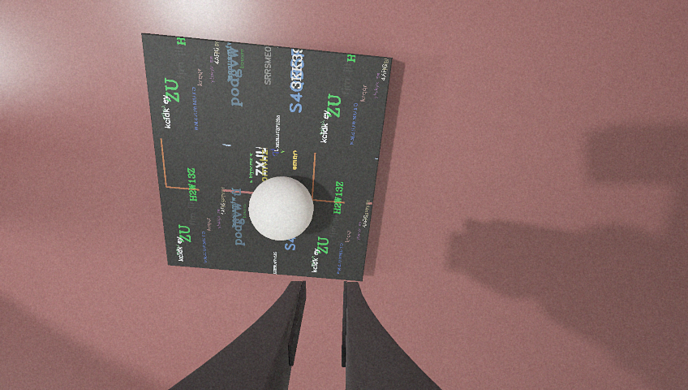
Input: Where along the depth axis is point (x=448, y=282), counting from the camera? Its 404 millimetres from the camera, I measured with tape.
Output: 404 millimetres
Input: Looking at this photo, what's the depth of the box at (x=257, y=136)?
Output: 315 millimetres
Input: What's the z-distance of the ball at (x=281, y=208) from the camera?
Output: 283 millimetres
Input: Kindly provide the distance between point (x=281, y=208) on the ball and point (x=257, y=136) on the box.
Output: 76 millimetres
